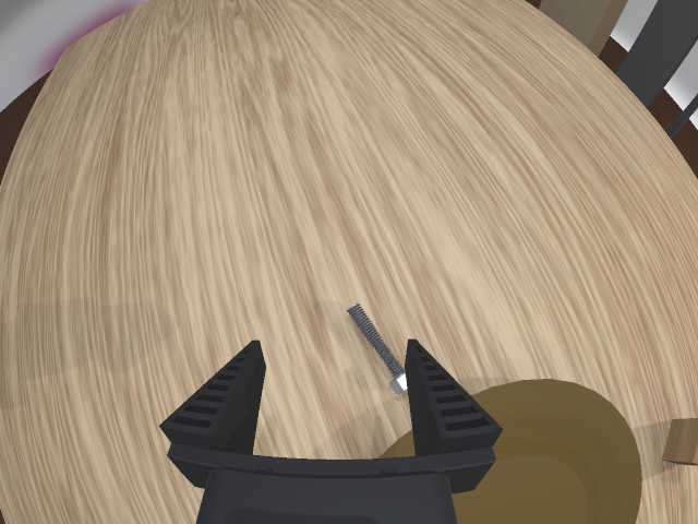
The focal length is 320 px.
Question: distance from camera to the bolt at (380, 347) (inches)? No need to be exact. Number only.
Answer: 8

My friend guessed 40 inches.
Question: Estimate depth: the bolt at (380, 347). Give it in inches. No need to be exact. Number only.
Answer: 8

